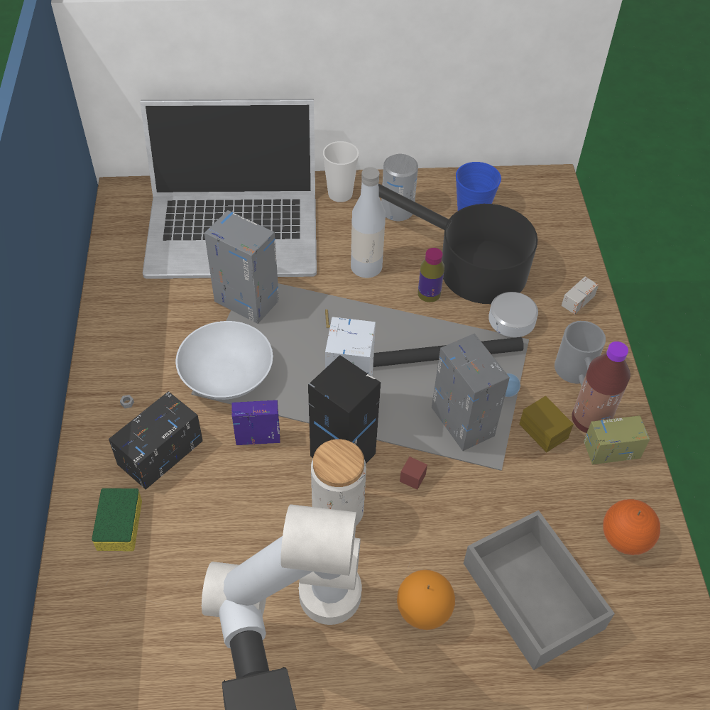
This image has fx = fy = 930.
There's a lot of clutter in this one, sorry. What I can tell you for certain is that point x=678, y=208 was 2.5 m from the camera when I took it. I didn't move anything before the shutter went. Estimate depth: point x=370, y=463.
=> The camera is 1.16 m from point x=370, y=463.
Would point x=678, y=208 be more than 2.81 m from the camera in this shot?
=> no
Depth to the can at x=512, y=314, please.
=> That's 1.27 m.
